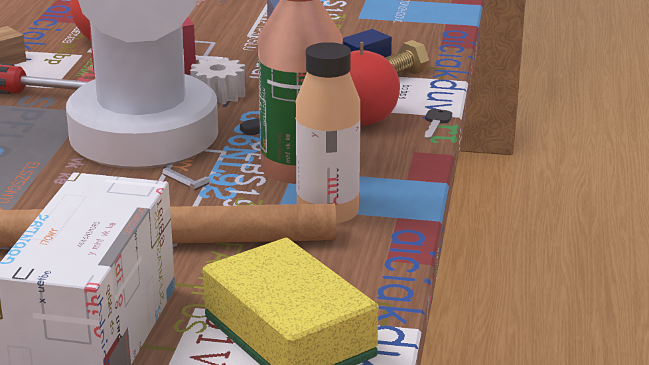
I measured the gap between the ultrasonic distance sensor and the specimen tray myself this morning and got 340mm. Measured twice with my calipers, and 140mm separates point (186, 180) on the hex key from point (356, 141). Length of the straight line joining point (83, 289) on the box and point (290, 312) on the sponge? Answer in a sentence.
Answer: A straight line from point (83, 289) on the box to point (290, 312) on the sponge would be 120mm long.
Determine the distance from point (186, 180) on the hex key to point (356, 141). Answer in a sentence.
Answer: The segment joining point (186, 180) on the hex key and point (356, 141) has a length of 140mm.
